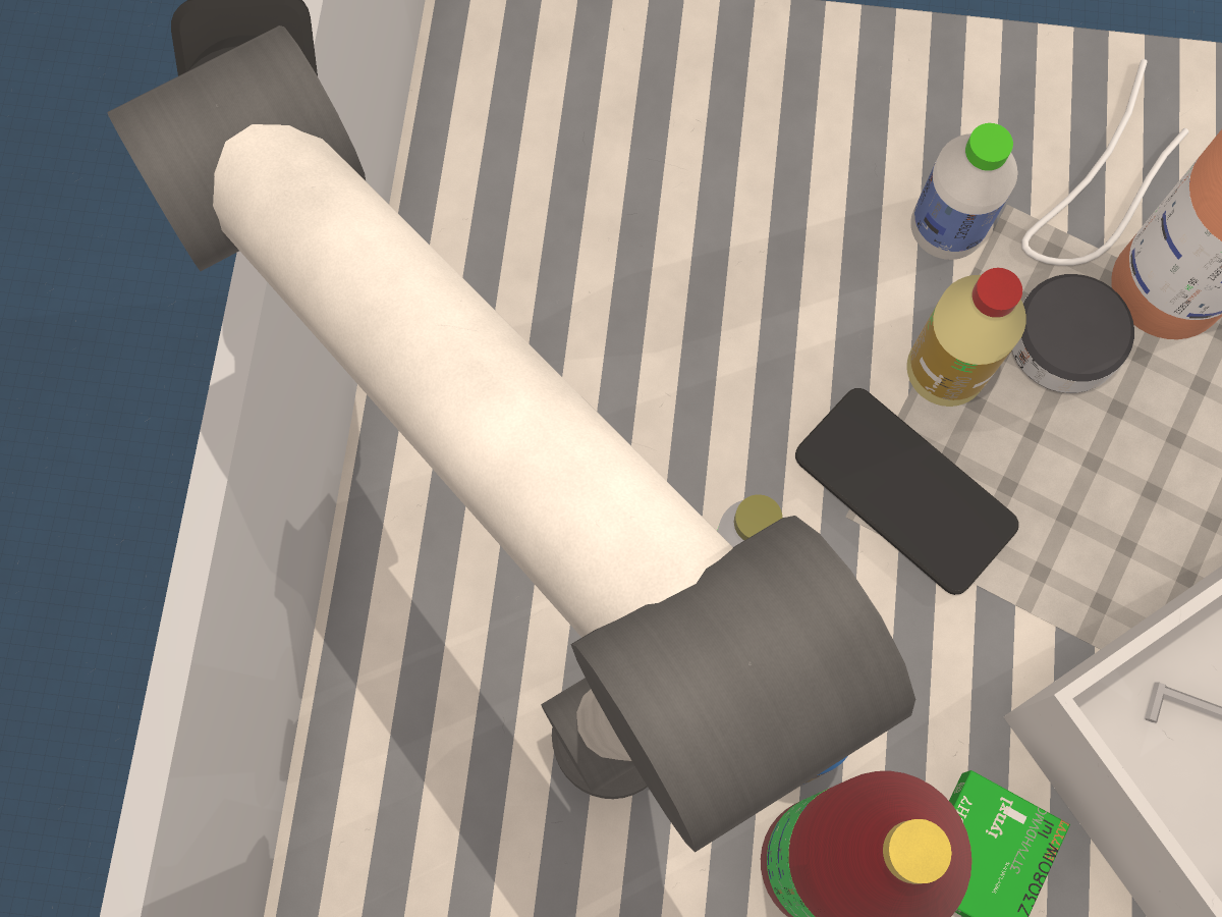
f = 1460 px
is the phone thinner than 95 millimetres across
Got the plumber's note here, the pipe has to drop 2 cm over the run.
yes
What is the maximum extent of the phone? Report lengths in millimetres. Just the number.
158
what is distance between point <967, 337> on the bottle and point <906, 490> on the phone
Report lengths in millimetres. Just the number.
135
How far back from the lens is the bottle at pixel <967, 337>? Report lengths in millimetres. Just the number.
985
